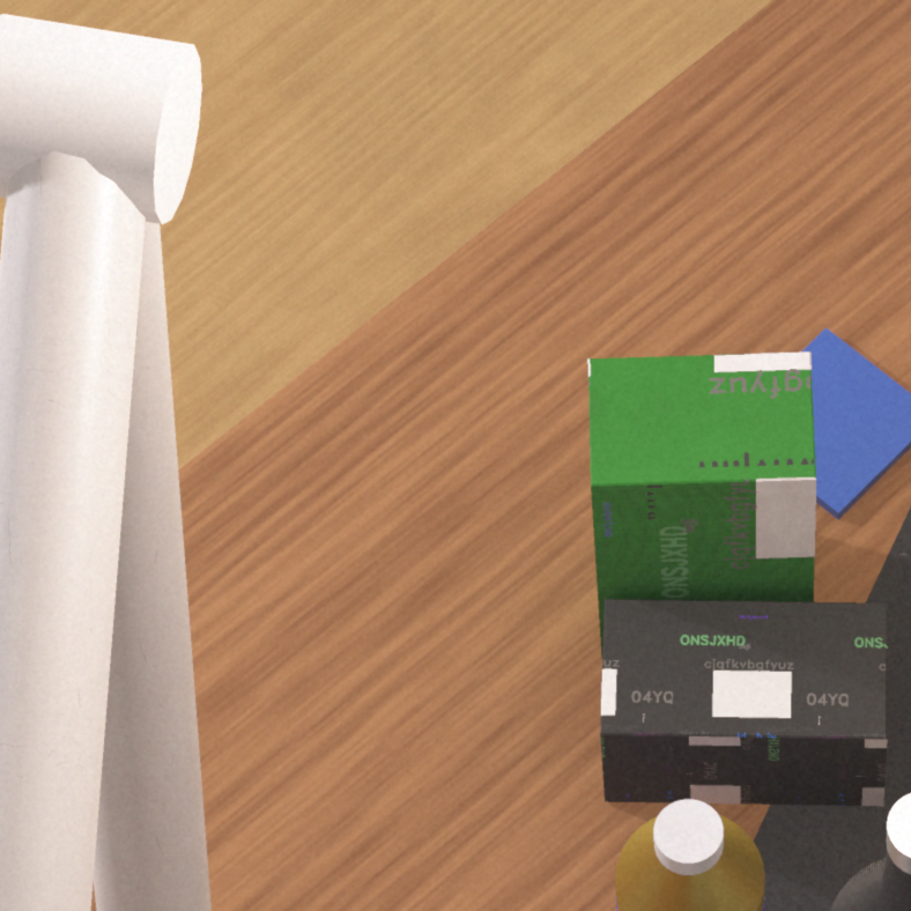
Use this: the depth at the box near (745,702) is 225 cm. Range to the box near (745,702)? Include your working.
Distance = 225.0 cm (as stated)
No estimate is needed, so the answer is 225.0 cm.
